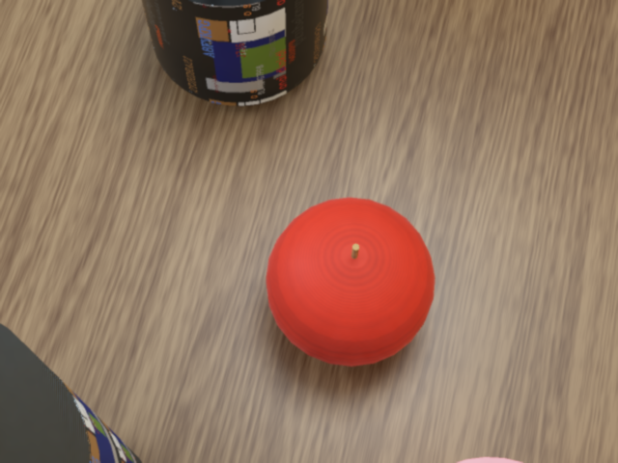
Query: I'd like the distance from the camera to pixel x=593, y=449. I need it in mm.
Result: 420 mm
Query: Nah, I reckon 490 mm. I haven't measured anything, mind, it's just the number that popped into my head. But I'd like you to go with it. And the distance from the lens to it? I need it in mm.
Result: 420 mm
